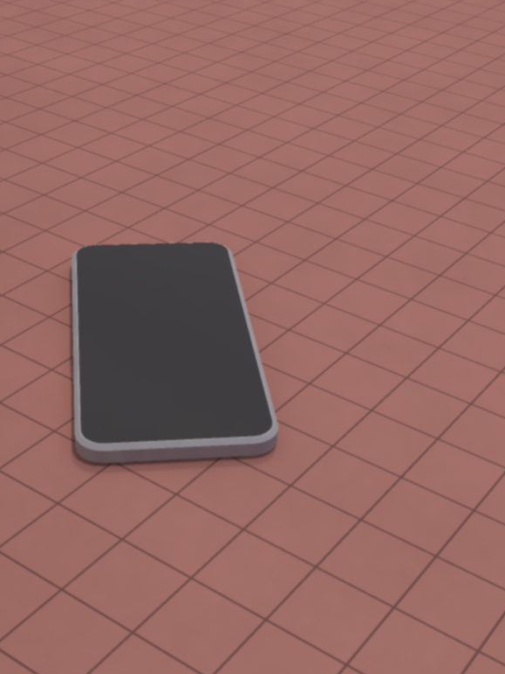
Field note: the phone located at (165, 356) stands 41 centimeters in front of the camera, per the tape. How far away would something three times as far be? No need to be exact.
123 centimeters
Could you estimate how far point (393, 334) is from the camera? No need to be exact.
Approx. 45 centimeters
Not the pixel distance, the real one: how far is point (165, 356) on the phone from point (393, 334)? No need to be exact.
Approx. 10 centimeters
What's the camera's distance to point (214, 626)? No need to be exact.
Approx. 31 centimeters
